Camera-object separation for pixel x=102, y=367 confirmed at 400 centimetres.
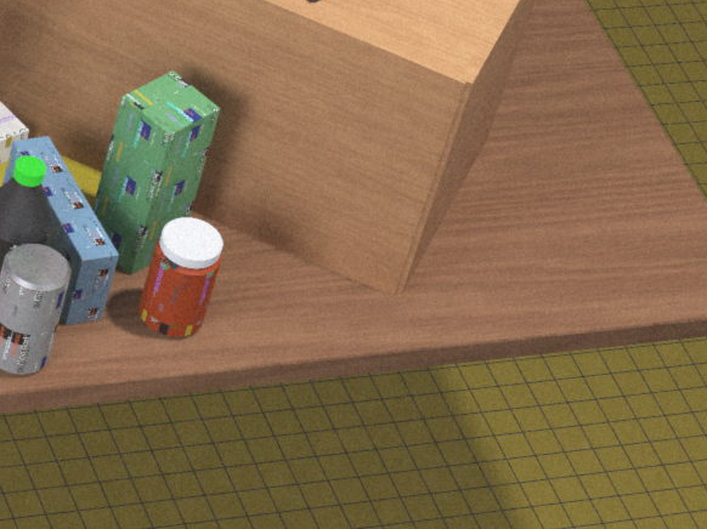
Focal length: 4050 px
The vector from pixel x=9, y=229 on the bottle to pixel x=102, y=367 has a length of 18 centimetres.
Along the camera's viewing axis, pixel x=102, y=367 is 400 centimetres out.
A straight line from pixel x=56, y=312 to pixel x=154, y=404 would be 128 centimetres long.
